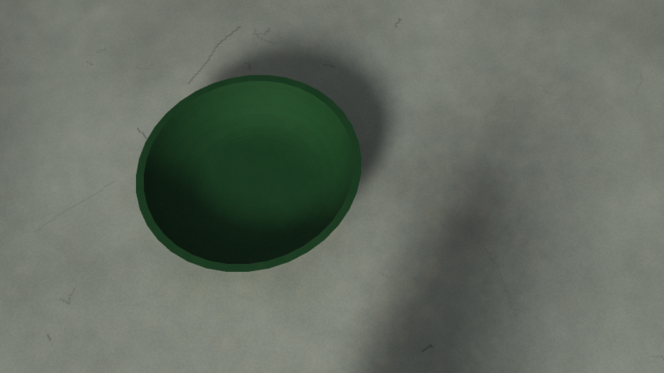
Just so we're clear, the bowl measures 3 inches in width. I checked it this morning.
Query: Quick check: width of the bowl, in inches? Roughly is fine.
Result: 3
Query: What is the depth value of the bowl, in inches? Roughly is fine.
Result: 9
